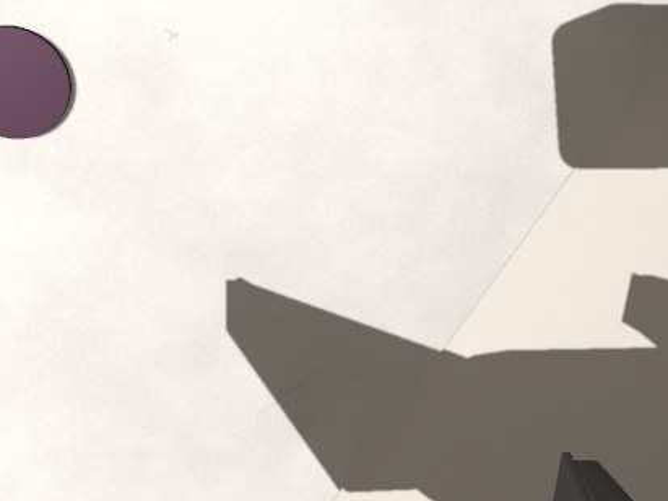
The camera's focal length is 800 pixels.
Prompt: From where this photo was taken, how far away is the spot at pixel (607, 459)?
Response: 24.5 cm

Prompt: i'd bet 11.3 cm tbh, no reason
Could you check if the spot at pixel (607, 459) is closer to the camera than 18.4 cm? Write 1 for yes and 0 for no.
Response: 0

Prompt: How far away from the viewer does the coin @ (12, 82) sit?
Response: 17.3 cm

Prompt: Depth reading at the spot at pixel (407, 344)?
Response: 21.6 cm

